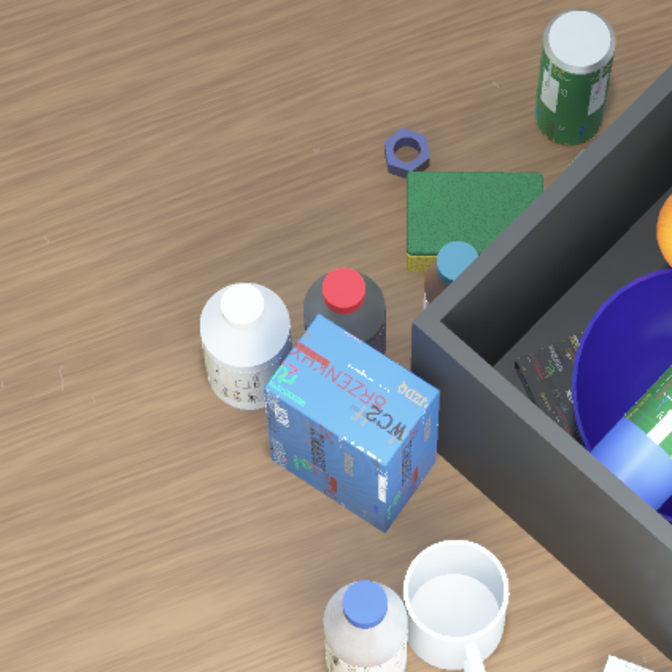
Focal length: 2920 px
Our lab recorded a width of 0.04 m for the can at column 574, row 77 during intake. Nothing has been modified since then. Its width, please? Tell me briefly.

According to the information above, 0.04 m.

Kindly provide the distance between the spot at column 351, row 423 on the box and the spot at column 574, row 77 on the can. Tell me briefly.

Straight line: 0.25 m.

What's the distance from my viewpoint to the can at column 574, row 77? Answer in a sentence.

The depth is 1.65 m.

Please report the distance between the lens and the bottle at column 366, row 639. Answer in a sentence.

The depth is 1.53 m.

